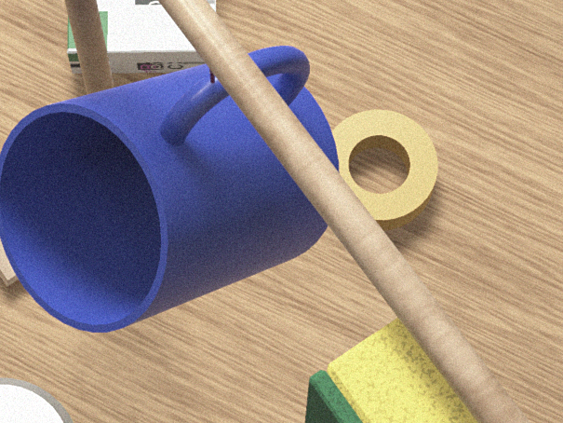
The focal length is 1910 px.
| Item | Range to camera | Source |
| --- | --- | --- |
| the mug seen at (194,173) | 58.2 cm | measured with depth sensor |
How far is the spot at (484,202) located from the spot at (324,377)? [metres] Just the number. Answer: 0.374
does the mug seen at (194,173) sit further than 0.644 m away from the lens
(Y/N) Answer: N
